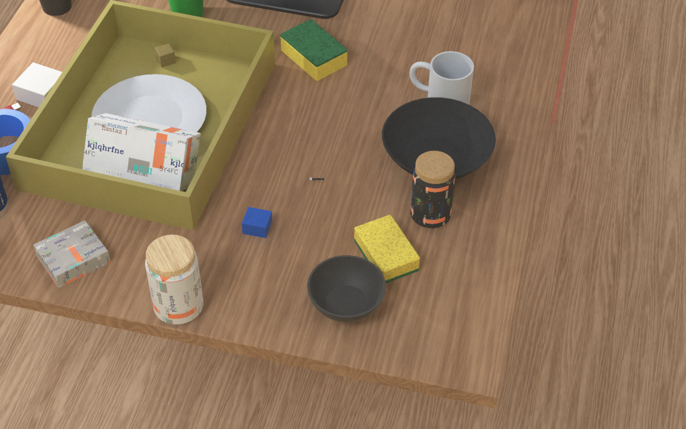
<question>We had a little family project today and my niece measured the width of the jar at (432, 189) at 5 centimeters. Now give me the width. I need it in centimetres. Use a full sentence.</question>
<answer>The jar at (432, 189) has a width of 5 centimeters.</answer>
